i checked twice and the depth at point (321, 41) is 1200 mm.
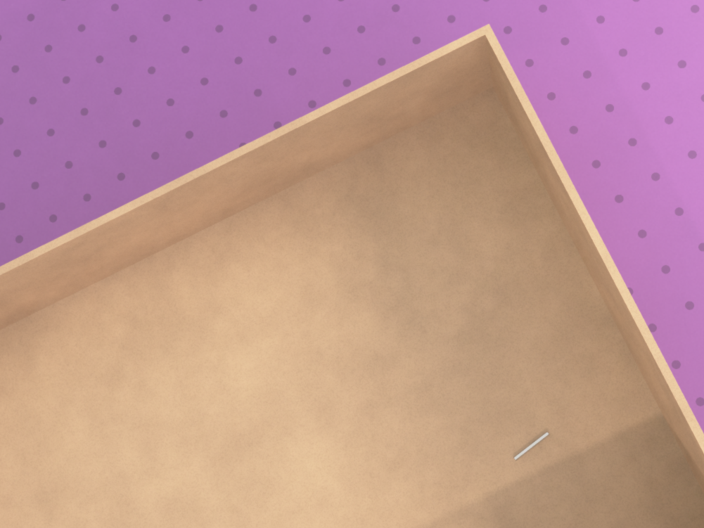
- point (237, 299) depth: 1165 mm
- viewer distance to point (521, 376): 1123 mm
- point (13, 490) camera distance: 1160 mm
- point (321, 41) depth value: 1200 mm
